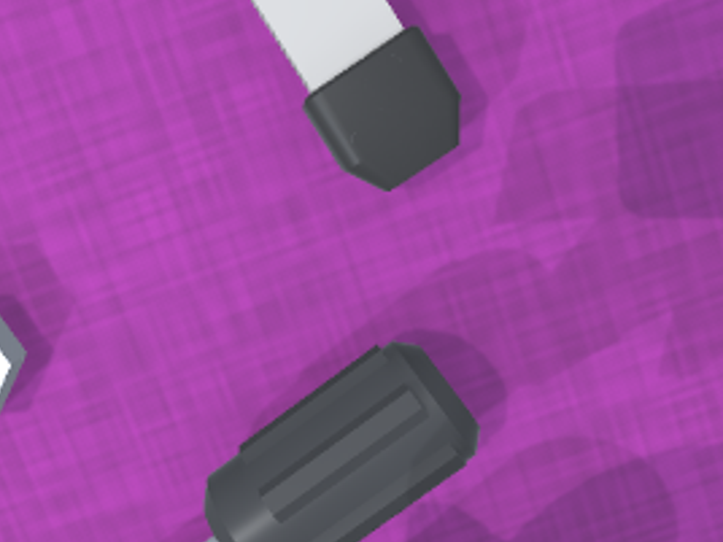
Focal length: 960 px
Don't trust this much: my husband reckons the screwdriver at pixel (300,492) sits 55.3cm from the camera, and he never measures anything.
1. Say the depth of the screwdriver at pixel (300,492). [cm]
13.5cm
